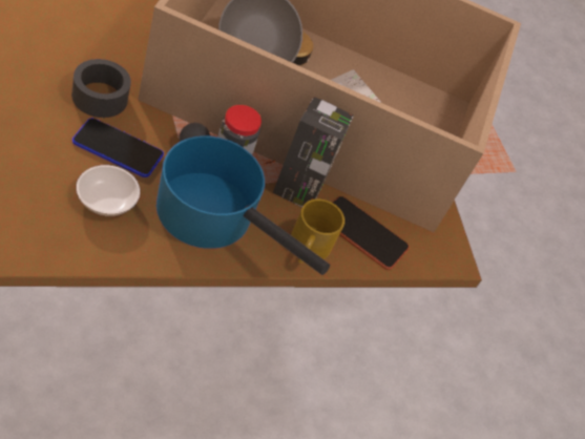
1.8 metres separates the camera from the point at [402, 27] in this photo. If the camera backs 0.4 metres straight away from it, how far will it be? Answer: 2.2 metres
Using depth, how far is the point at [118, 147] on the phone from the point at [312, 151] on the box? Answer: 0.3 metres
